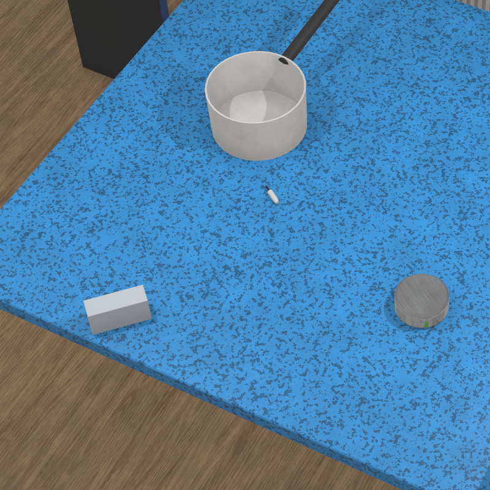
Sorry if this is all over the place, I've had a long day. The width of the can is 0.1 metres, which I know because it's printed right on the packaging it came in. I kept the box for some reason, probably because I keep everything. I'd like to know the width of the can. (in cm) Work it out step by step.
Physical span ≈ 10.0 cm (as stated)
So the width is 10.0 cm.
